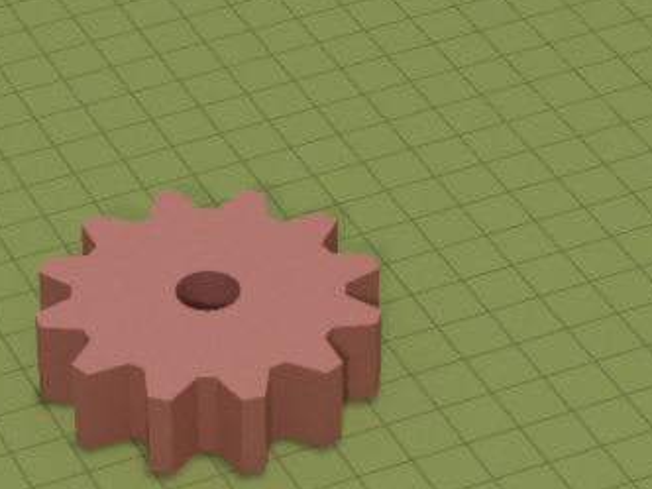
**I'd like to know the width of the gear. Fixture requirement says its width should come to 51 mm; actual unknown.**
49 mm

